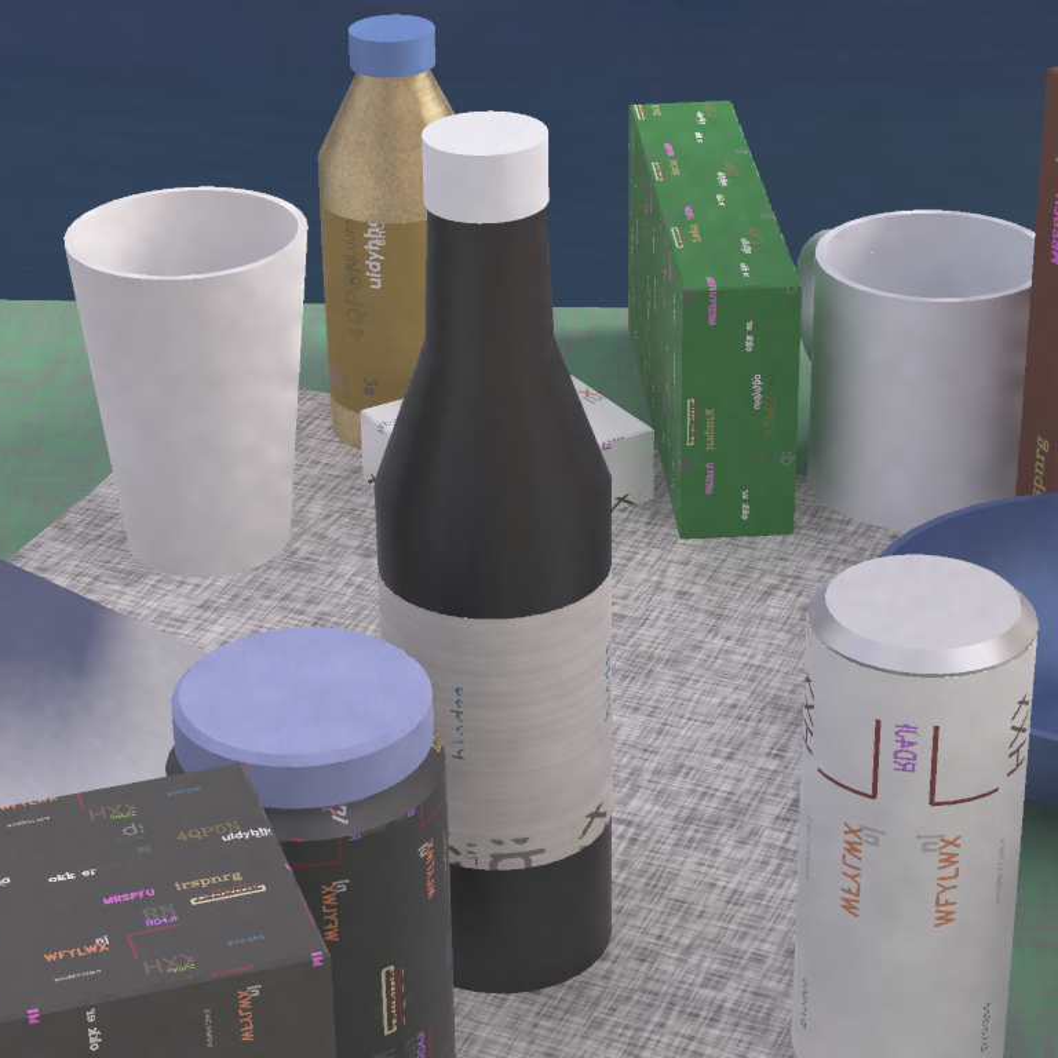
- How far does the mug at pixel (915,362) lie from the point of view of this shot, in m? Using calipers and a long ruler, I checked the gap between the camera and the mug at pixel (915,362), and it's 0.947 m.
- 0.947 m
